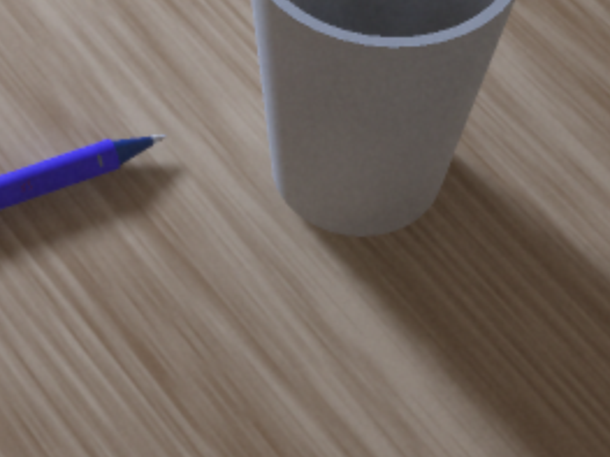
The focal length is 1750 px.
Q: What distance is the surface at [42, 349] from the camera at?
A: 44.8 centimeters.
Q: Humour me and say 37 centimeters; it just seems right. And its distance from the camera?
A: 44.8 centimeters.
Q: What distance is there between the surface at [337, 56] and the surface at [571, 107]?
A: 12.2 centimeters.
